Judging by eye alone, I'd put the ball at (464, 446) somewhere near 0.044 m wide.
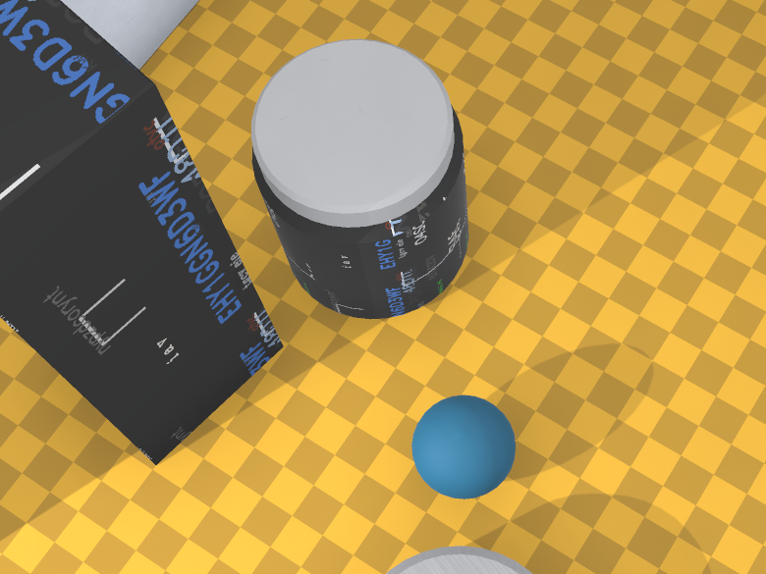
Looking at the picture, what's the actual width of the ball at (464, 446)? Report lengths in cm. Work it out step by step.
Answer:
Distance ≈ 45.7 cm
Edge pixels: (411, 447), (515, 447)
Size in pixels = 515 − 411 = 104 px
Focal length ≈ 1150 px
Real size = distance × size in pixels / focal length = 45.7 × 104 / 1150 = 4.1 cm
